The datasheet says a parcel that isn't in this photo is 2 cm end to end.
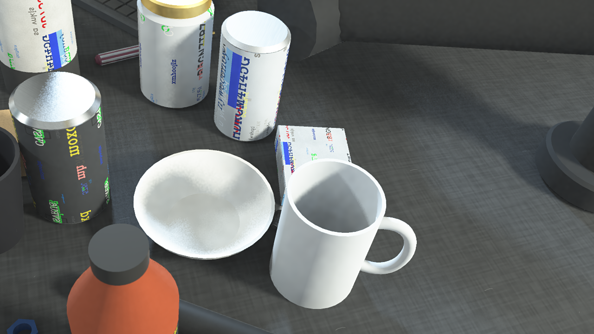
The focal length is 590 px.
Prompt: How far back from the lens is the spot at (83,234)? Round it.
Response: The camera is 51 cm from the spot at (83,234).

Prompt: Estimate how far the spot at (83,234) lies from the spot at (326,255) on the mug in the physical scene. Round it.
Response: The distance is about 22 cm.

